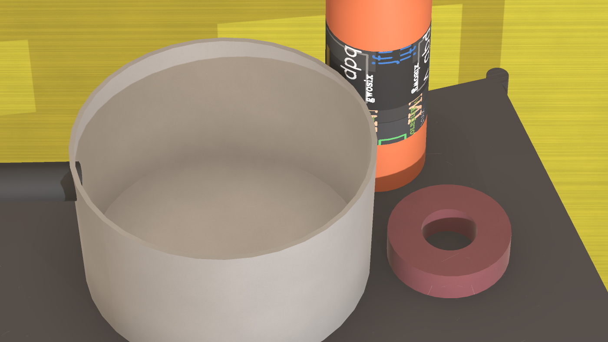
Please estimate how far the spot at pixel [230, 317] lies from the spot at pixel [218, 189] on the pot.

Approximately 0.5 feet.

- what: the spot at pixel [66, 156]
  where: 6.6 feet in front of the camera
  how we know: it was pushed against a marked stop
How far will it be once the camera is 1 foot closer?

5.6 feet.

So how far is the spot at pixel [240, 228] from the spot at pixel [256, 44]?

Approximately 0.4 feet.

